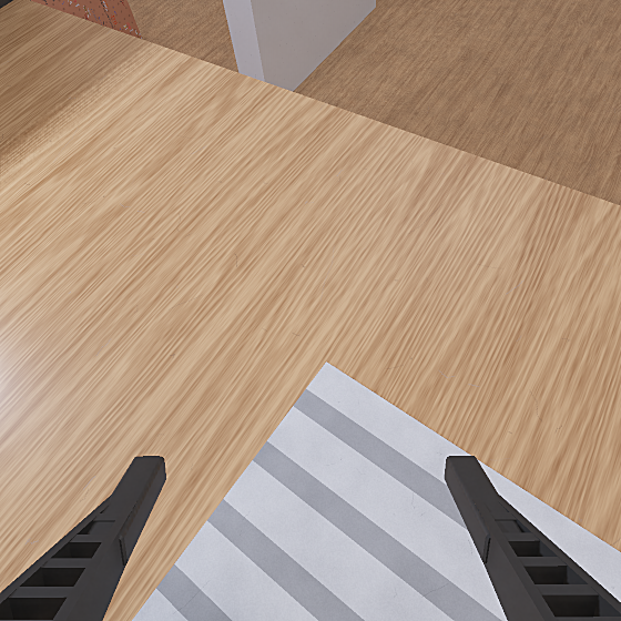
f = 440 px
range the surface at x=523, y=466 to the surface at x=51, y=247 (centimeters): 39
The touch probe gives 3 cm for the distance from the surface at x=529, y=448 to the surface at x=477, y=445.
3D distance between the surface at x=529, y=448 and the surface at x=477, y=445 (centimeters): 3
